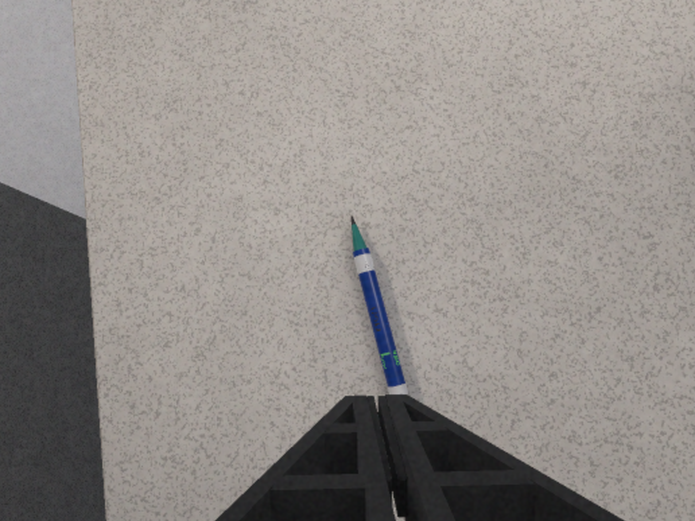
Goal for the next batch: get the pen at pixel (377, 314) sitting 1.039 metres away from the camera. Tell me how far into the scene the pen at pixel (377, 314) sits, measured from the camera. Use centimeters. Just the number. 23.4
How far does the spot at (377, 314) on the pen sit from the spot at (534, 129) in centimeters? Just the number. 13.5
